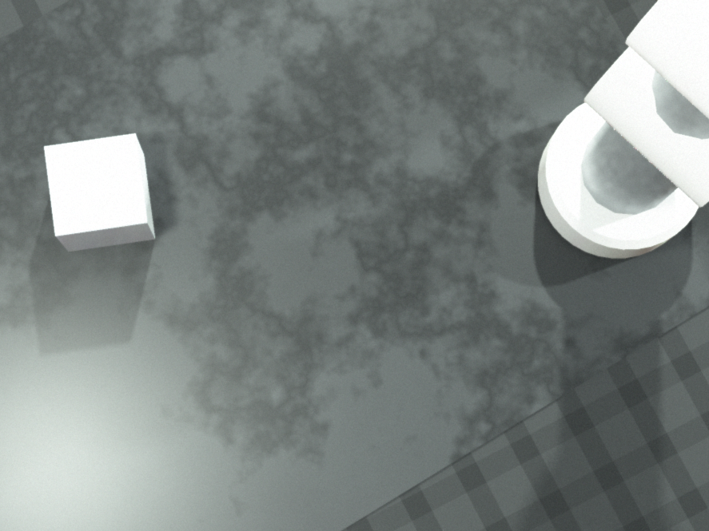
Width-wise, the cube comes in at 0.049 metres.
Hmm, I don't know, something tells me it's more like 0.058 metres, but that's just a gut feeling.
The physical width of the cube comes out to 0.049 metres.
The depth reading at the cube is 0.77 metres.
